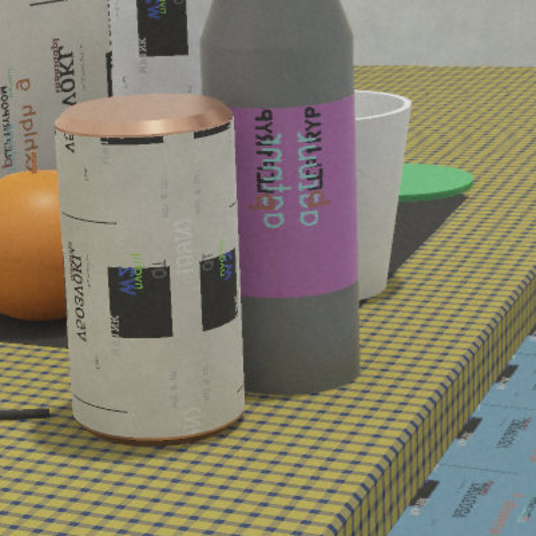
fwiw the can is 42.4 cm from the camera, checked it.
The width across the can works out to 4.6 cm.
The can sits 42.4 cm from the camera.
